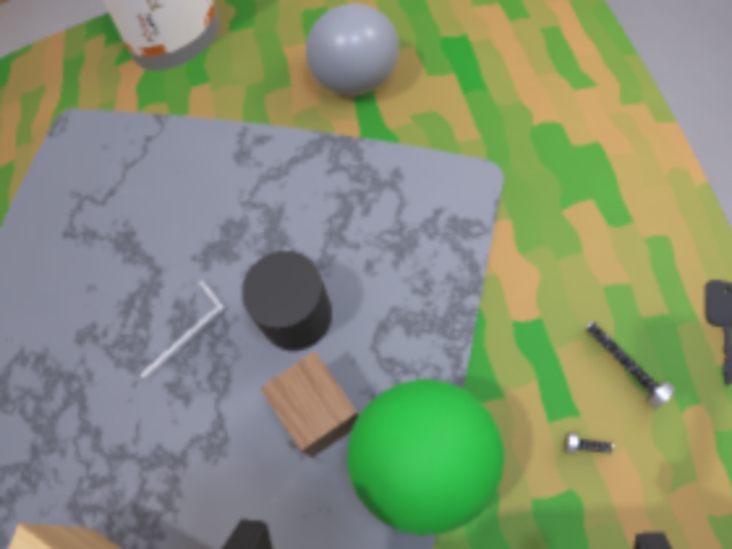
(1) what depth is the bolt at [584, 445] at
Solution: 265 mm
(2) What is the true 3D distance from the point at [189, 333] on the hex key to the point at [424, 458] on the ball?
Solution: 155 mm
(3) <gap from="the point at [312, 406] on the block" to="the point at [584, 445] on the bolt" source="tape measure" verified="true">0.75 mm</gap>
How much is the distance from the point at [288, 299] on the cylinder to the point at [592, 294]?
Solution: 159 mm
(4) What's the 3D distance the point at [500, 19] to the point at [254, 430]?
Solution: 315 mm
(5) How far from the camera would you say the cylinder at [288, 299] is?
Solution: 275 mm
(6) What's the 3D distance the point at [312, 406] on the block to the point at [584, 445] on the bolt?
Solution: That 0.75 mm doesn't fit this picture. I'd estimate 130 mm.
